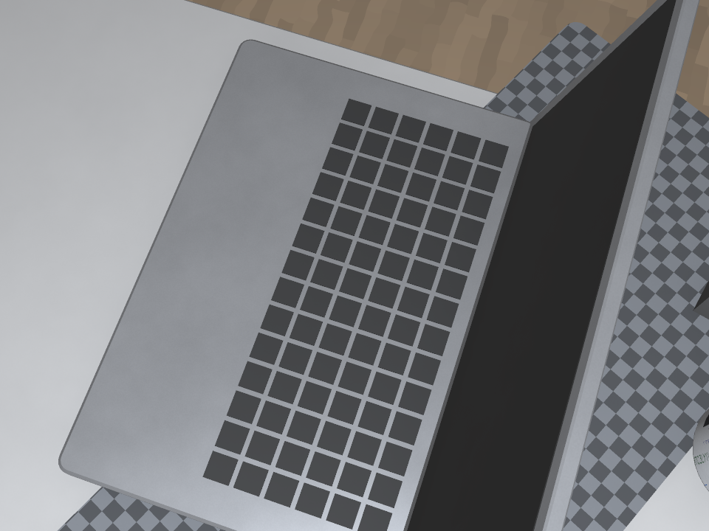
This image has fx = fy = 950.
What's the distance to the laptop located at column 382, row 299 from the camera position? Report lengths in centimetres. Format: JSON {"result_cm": 58.7}
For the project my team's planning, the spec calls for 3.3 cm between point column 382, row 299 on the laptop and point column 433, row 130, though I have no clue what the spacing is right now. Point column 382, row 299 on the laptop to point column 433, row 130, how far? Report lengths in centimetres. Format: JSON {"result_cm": 12.2}
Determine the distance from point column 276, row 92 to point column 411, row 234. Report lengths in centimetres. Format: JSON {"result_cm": 13.6}
